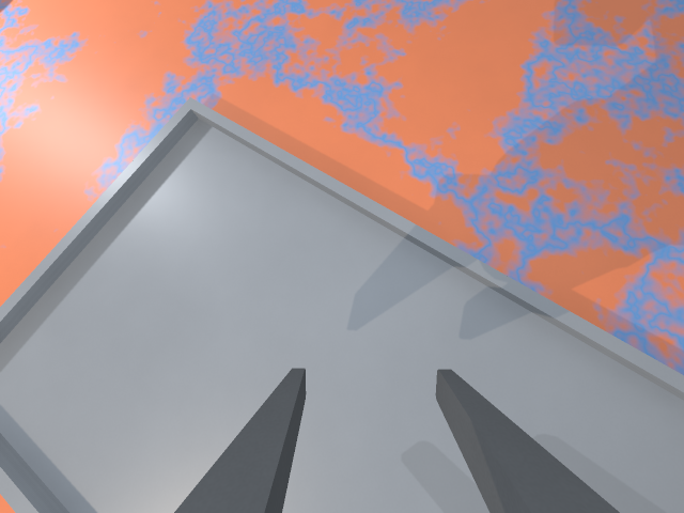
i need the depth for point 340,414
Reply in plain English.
The camera is separated from point 340,414 by 11.9 cm.
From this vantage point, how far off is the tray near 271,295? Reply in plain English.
The depth of the tray near 271,295 is 13.5 cm.
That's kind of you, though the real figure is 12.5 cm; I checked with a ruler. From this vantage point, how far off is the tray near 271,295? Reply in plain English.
The z-distance from the camera to the tray near 271,295 is 12.5 cm.
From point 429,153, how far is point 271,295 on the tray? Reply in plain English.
From point 271,295 on the tray to point 429,153 it is 11 cm.
